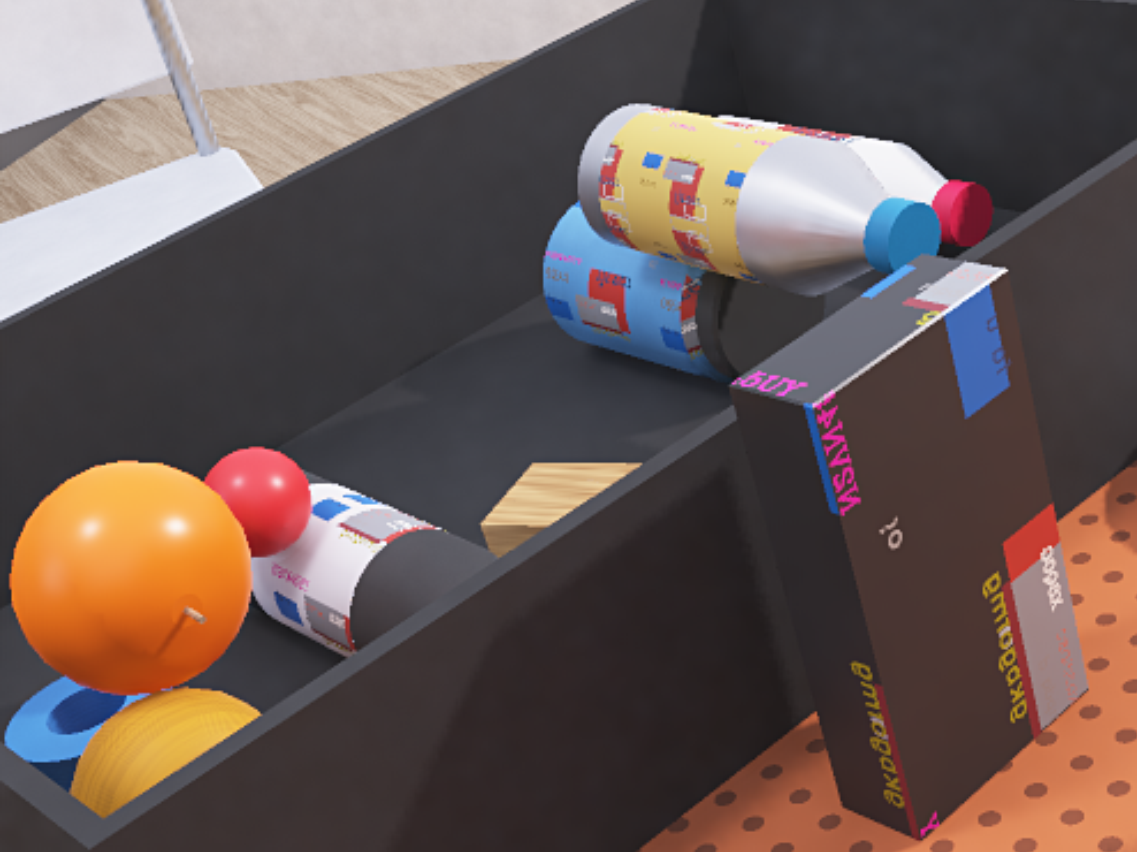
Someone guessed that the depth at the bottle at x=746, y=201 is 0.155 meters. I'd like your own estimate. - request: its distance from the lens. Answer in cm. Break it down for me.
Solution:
True size ≈ 6.1 cm
Edge pixels: (741, 277), (778, 129)
Size in pixels = √((778 − 741)² + (277 − 129)²) = 153 px
Focal length ≈ 2150 px
Distance = focal length × true size ÷ size in pixels = 2150 × 6.1 ÷ 153 = 85.7 cm
